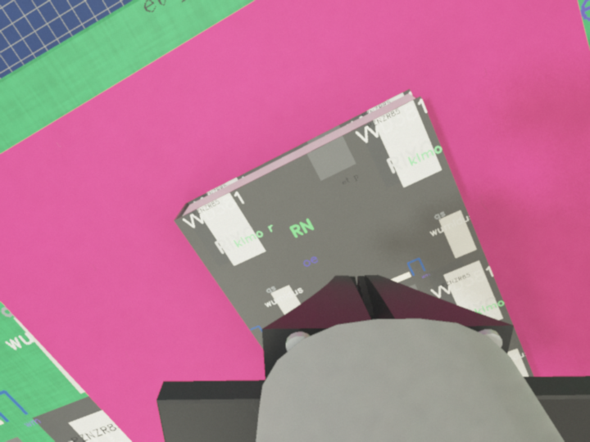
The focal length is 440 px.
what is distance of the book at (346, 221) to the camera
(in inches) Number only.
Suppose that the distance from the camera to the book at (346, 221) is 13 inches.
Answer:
13
